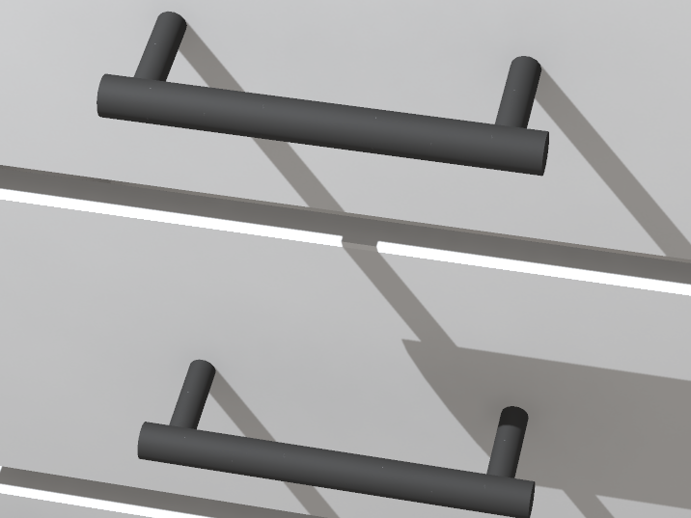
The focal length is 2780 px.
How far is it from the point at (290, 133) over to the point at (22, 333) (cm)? Roughly 16.4 centimeters.
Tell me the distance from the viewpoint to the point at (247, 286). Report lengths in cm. Roughly 78 centimeters.
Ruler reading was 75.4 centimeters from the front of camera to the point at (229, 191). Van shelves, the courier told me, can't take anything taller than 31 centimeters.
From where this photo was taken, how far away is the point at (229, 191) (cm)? 75.4 centimeters.
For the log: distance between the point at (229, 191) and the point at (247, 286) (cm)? Roughly 3.7 centimeters.
